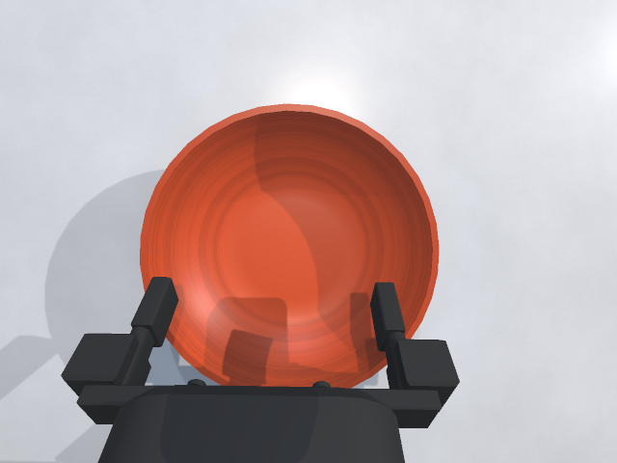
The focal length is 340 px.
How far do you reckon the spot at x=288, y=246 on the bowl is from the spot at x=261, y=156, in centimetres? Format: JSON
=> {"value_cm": 4.8}
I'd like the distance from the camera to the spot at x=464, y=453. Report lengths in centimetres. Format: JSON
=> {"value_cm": 19.4}
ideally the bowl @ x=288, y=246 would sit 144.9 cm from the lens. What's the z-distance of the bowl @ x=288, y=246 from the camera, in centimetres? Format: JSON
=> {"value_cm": 17.7}
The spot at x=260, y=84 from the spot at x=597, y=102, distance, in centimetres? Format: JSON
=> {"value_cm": 18.4}
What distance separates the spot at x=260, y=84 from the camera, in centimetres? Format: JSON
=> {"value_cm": 17.6}
